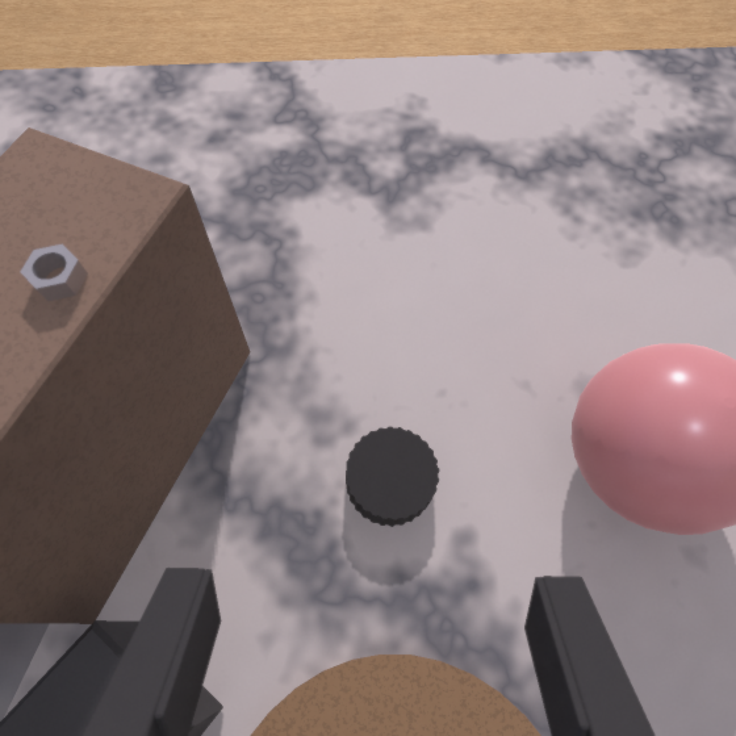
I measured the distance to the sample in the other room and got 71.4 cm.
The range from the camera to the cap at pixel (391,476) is 17.5 cm.
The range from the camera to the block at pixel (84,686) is 13 cm.
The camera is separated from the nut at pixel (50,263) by 11.4 cm.
